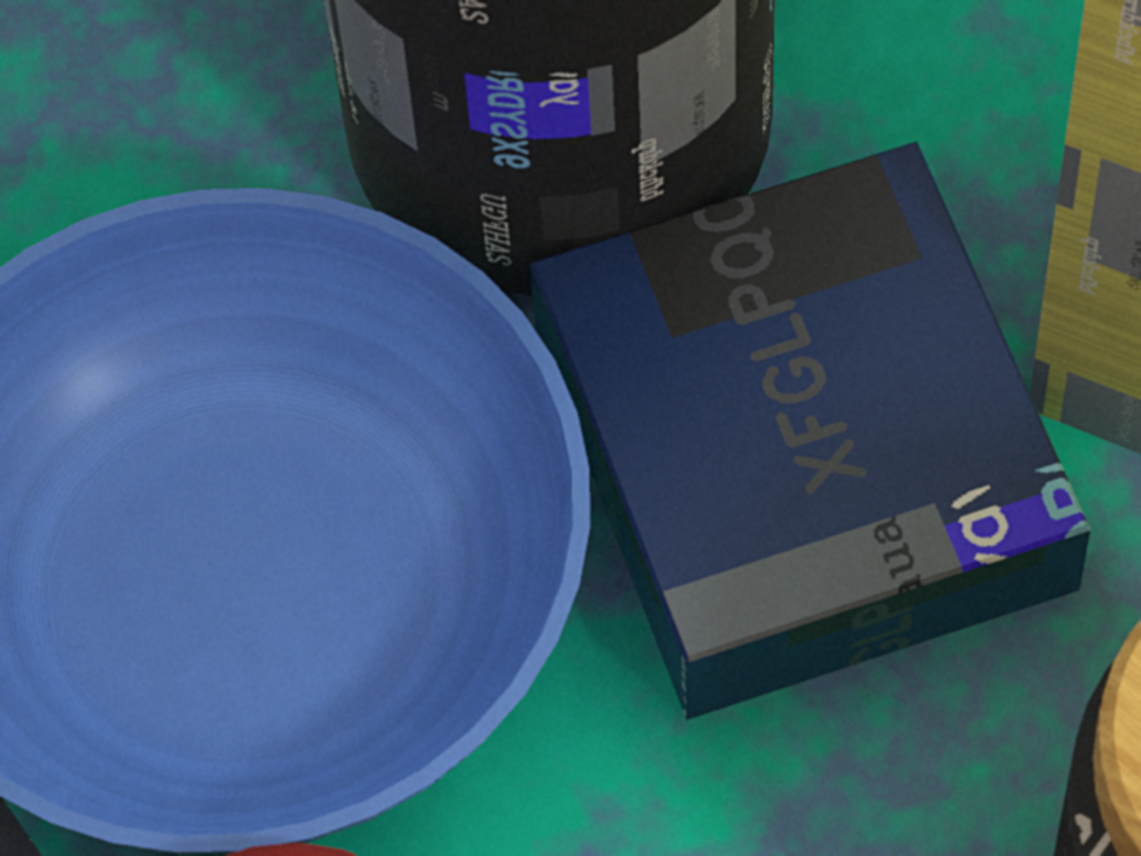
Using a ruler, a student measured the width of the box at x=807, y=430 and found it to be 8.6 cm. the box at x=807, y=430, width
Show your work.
True size = 8.6 cm, as given
No estimate is needed, so the answer is 8.6 cm.
